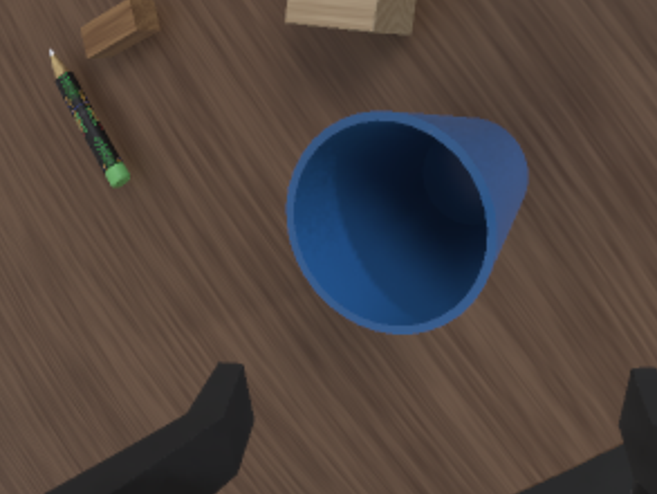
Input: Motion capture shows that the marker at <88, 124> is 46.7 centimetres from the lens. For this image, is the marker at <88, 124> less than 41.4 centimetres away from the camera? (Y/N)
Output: N
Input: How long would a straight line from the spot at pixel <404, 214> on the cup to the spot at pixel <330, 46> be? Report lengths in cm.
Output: Approx. 11.1 centimetres
